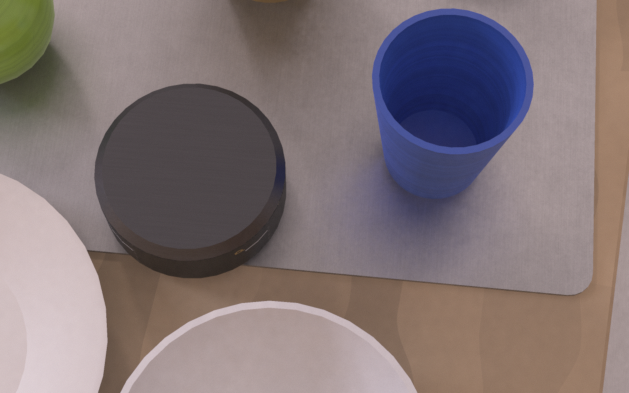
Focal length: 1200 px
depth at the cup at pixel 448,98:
562 mm
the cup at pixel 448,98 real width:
66 mm
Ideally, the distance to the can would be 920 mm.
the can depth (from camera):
526 mm
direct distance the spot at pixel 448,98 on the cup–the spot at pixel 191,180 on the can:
129 mm
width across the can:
84 mm
